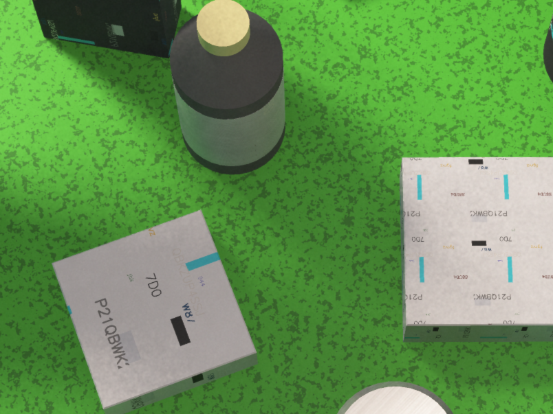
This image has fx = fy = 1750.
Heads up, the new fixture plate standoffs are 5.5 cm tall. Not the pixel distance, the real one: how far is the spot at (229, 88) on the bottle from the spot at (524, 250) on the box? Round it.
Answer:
21 cm
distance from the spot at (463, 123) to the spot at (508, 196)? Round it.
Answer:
8 cm
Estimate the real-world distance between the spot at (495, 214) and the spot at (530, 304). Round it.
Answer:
6 cm
